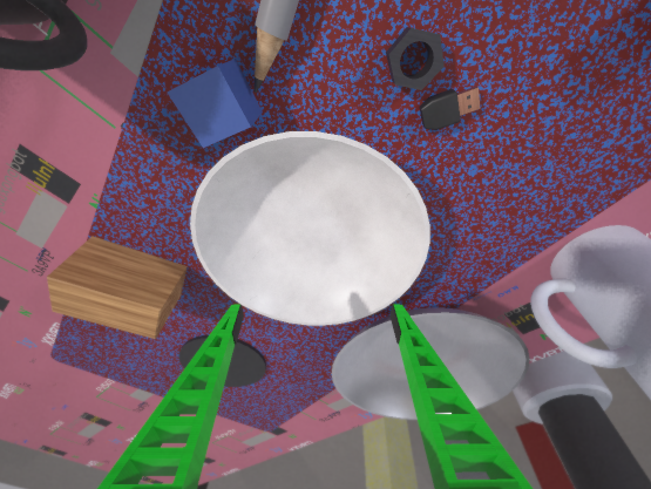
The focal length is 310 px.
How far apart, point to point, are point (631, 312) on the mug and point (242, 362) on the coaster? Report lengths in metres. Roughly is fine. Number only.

0.33

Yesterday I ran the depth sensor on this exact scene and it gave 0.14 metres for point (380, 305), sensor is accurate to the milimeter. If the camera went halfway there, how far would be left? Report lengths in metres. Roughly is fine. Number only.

0.07

